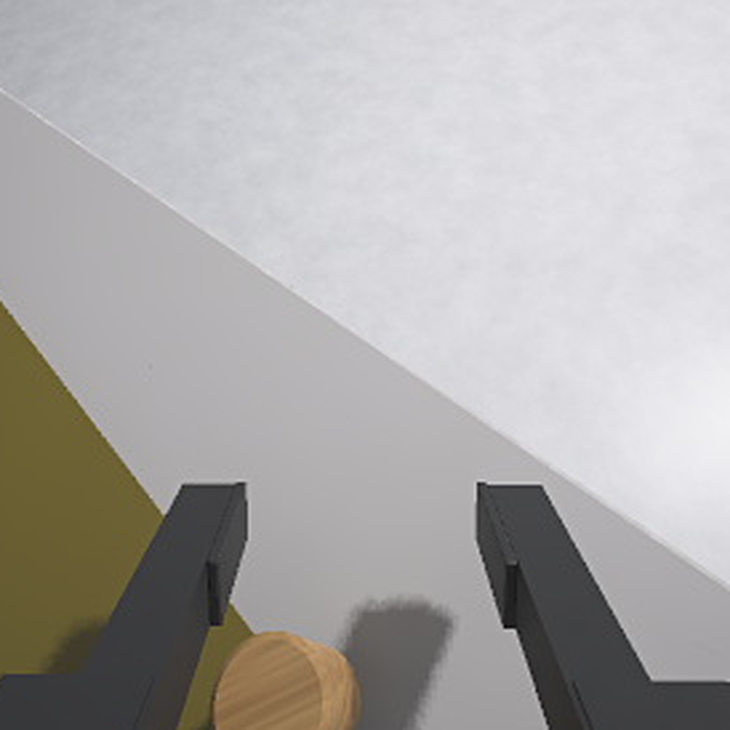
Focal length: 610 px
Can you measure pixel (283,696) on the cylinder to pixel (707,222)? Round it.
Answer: approx. 1.02 m
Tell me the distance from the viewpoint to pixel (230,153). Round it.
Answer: approx. 1.11 m
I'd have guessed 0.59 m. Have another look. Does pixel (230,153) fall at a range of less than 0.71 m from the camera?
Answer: no
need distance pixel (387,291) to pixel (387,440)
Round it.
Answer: approx. 0.77 m
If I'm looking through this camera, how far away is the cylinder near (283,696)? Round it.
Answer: approx. 0.12 m
